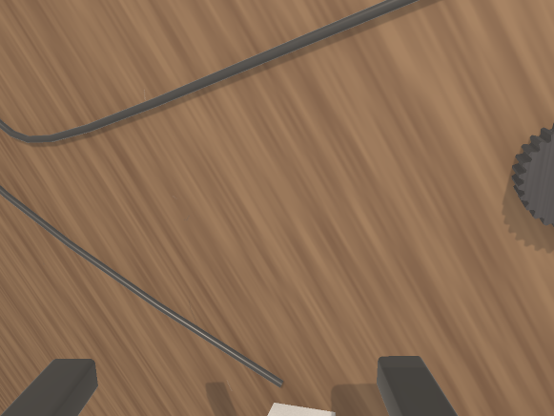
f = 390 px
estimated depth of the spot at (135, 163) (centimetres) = 15.7
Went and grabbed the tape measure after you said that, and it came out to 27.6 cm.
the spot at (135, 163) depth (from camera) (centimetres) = 27.6
